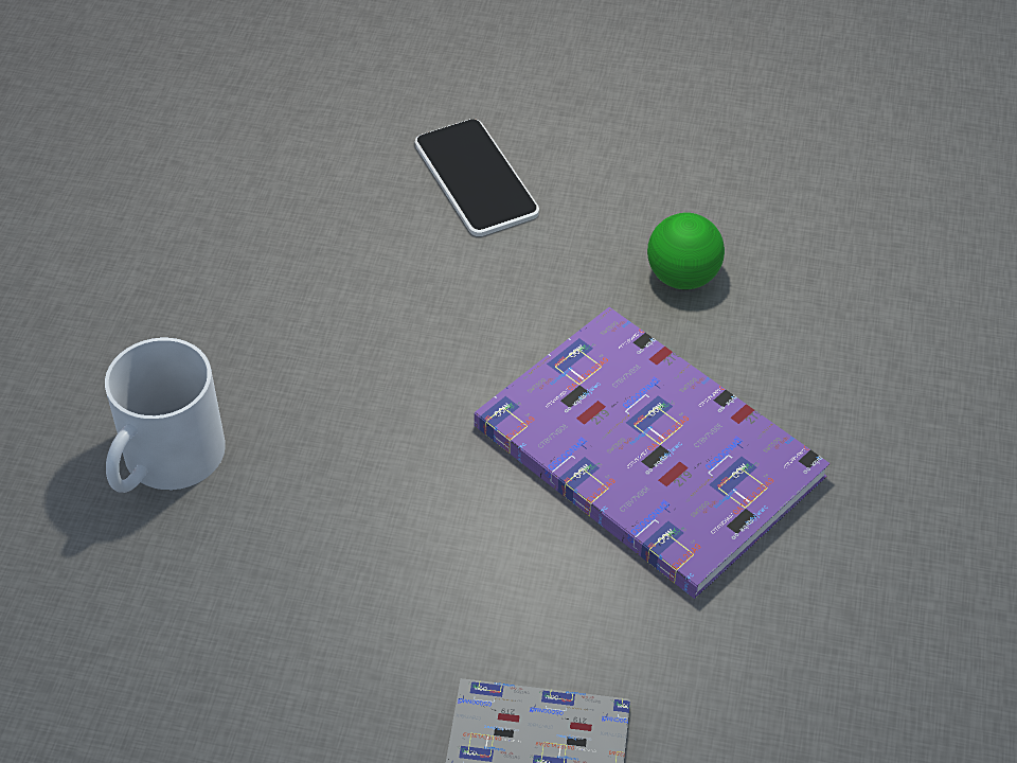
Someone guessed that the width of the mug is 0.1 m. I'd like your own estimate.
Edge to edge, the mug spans 0.08 m.
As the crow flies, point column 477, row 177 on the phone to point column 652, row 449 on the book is 0.35 m.
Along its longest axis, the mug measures 0.12 m.
